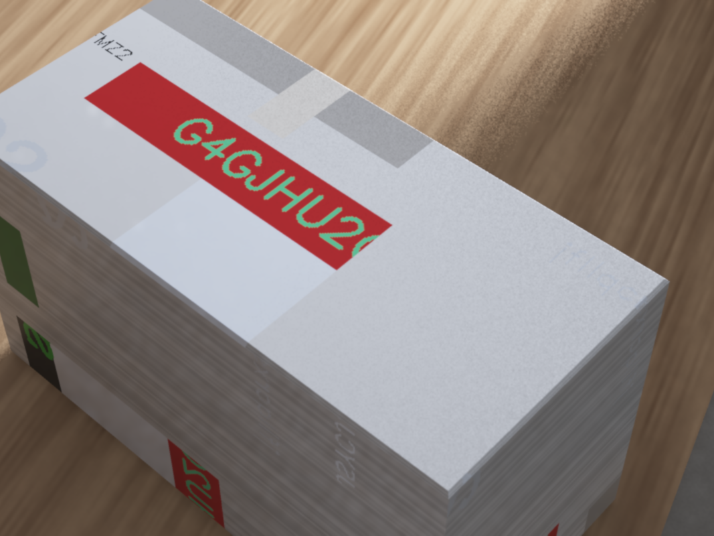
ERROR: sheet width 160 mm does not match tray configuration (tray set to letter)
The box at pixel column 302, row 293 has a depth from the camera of 256 mm.
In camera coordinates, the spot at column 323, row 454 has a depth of 251 mm.
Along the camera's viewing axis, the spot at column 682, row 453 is 322 mm out.
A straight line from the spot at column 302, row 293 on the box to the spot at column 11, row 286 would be 89 mm long.
